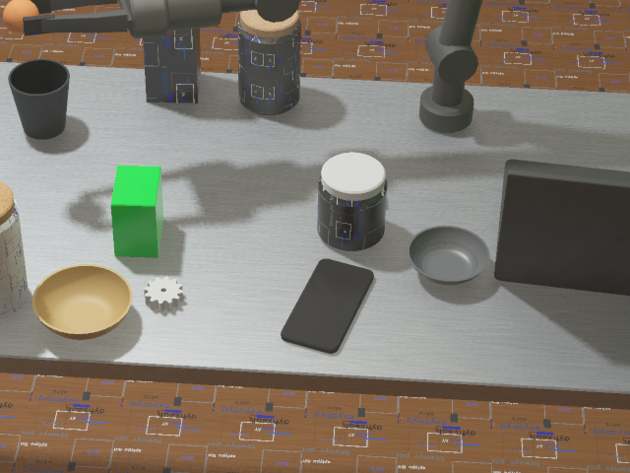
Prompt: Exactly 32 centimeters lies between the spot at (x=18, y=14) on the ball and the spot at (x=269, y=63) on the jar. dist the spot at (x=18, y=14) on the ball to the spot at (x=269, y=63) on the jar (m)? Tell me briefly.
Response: It comes to 0.32m.

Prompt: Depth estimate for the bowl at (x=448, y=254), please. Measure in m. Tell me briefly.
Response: The depth is 1.81m.

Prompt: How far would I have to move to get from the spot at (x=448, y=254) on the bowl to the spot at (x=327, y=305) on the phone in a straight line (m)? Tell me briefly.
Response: 0.16m

